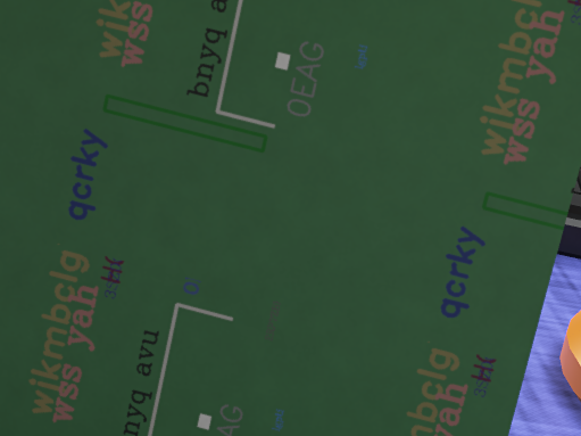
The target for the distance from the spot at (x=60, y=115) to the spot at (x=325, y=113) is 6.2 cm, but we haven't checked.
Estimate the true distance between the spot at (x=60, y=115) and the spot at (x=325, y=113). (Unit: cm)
3.7 cm

